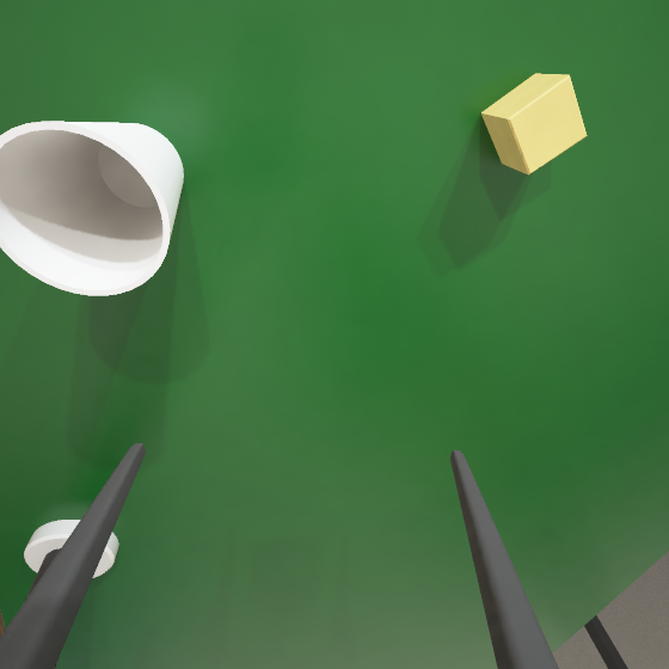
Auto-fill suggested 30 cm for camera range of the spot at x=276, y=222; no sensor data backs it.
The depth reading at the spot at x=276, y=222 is 31 cm.
